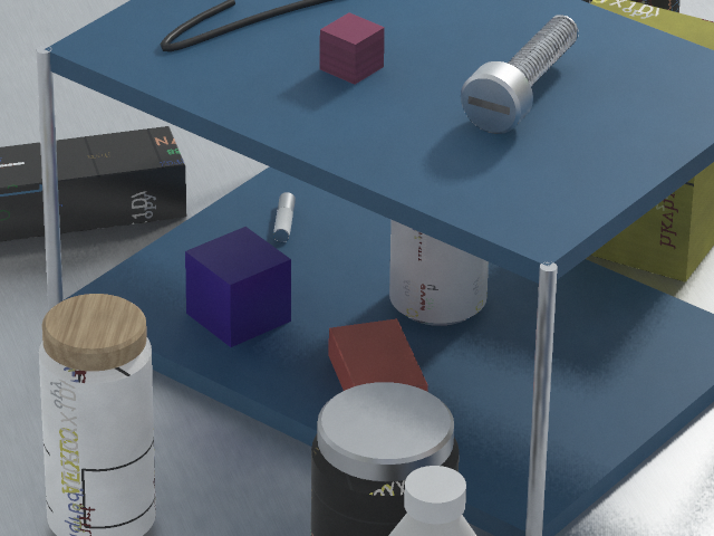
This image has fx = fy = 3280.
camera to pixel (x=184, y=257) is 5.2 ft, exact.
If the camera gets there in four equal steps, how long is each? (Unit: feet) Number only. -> 1.3
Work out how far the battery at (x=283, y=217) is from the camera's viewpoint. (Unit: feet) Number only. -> 5.3
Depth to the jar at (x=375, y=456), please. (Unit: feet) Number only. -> 4.3
